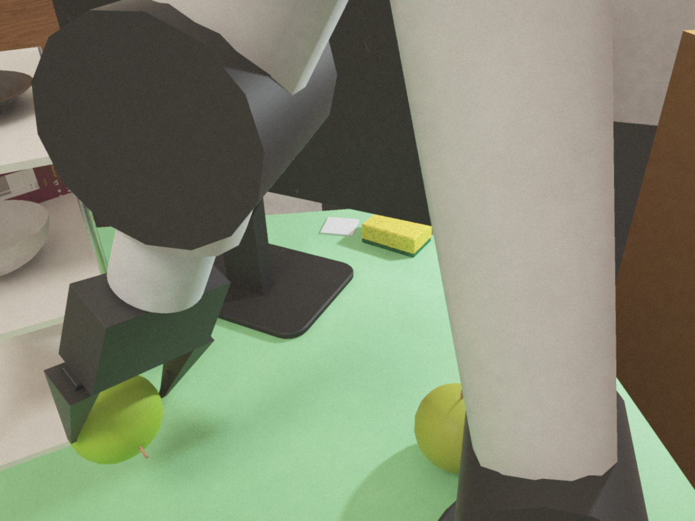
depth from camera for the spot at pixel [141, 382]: Relative to the camera, the spot at pixel [141, 382] sits at a depth of 43.9 centimeters.
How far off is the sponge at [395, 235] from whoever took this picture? In camera coordinates, the sponge at [395, 235] has a depth of 82.9 centimeters.
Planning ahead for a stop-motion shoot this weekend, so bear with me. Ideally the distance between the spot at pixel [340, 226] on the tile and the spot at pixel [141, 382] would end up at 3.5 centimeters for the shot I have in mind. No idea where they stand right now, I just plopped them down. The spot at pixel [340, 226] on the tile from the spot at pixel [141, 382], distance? As the crow flies, the spot at pixel [340, 226] on the tile to the spot at pixel [141, 382] is 51.2 centimeters.
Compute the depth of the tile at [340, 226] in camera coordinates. The range from the camera to the tile at [340, 226] is 90.9 centimeters.
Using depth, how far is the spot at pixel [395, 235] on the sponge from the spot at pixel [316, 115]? As the crow flies, the spot at pixel [395, 235] on the sponge to the spot at pixel [316, 115] is 52.8 centimeters.
